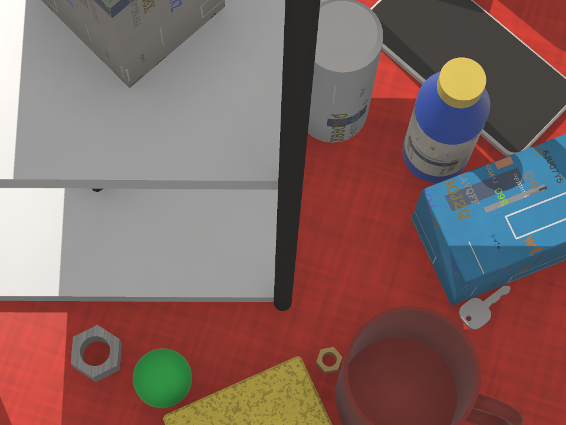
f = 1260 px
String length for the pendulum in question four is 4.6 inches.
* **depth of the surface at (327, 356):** 35 inches.
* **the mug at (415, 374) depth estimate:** 34.7 inches.
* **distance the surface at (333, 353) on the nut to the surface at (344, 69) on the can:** 8 inches.
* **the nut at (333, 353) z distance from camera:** 34.7 inches.
